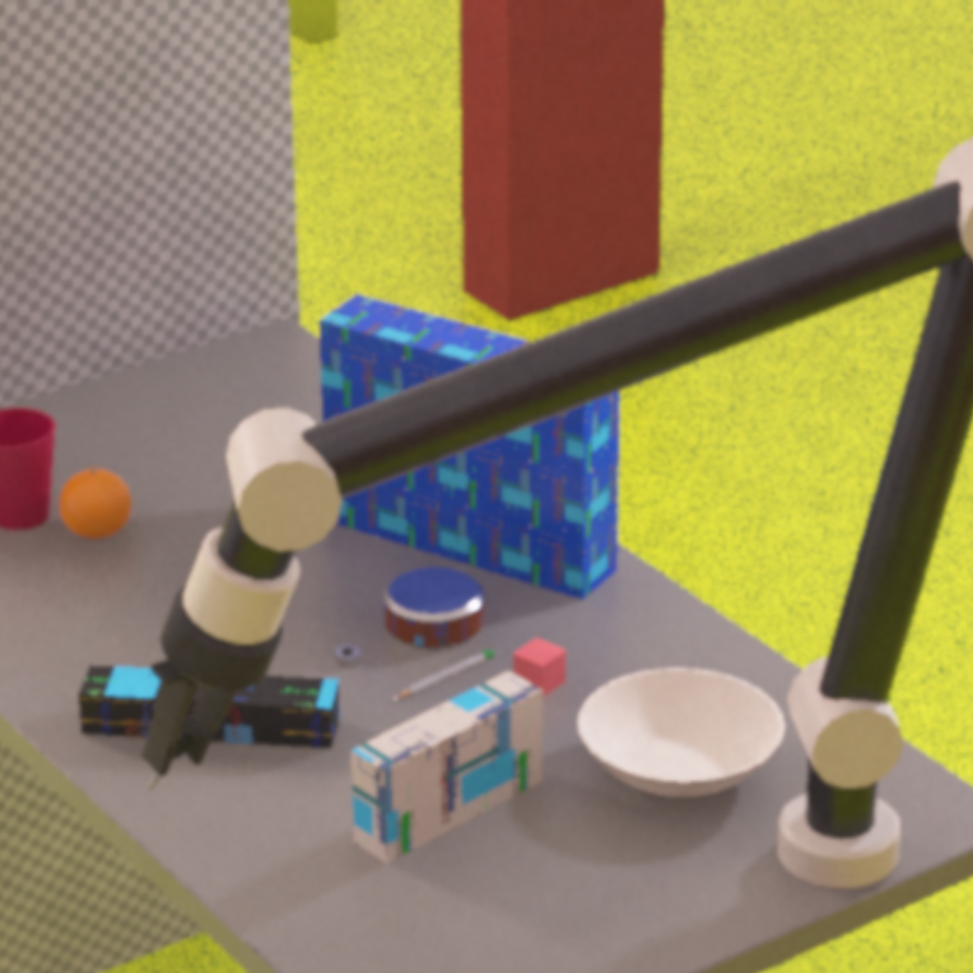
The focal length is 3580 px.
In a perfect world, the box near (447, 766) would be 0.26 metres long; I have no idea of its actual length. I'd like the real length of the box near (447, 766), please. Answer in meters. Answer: ~0.17 metres
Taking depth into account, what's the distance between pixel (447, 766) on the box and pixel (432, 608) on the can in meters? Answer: ~0.28 metres
